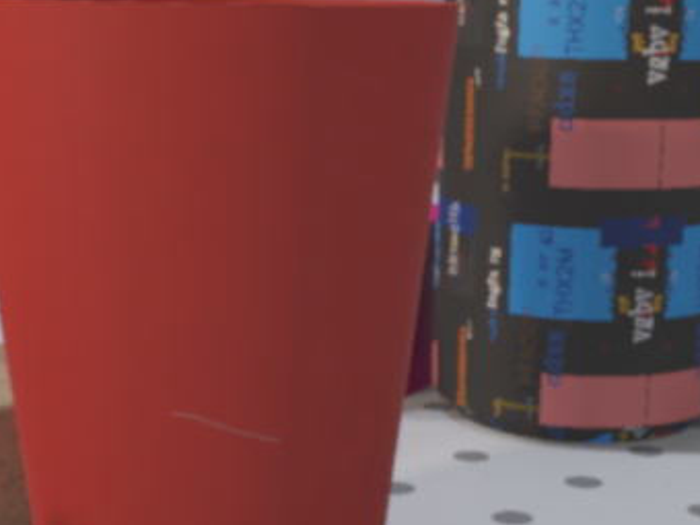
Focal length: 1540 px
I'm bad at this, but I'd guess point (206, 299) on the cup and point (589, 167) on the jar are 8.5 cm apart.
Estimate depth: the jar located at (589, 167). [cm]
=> I'd estimate 36.8 cm.
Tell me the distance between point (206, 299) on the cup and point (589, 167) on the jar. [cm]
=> My estimate is 15.5 cm.
